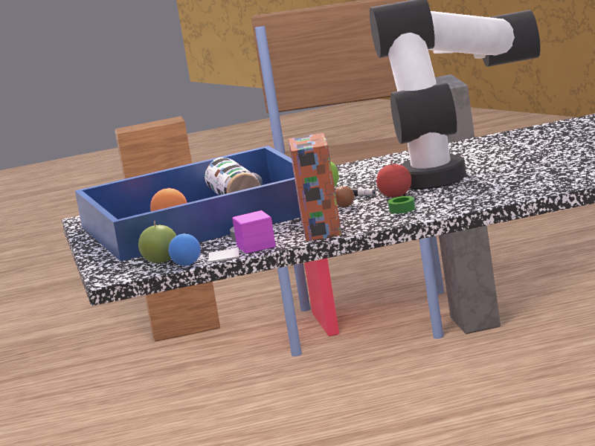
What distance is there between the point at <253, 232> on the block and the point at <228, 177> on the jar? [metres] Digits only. 0.28
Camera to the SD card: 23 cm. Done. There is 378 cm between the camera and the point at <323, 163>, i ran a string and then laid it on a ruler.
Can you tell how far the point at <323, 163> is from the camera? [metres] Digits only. 3.78
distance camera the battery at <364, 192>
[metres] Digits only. 4.03
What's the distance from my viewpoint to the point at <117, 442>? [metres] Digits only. 5.24
